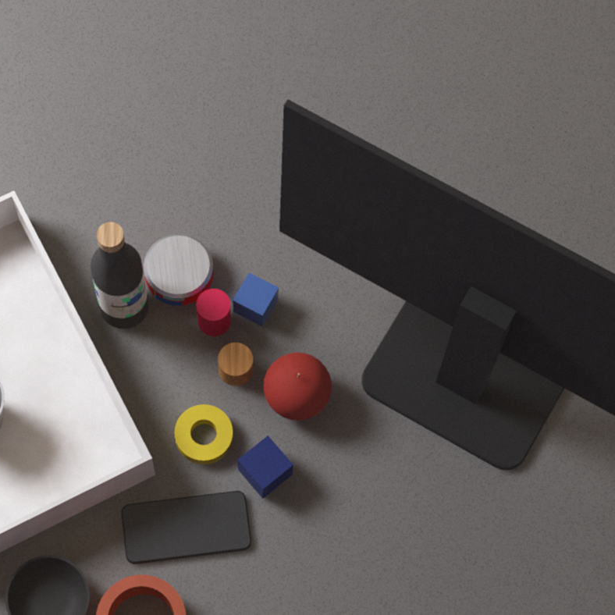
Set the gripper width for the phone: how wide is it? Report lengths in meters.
0.07 metres.
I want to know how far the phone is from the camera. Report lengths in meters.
2.08 metres.
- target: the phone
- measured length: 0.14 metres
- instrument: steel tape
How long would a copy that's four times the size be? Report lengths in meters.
0.56 metres.
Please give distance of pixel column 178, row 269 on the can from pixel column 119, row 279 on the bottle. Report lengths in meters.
0.14 metres.
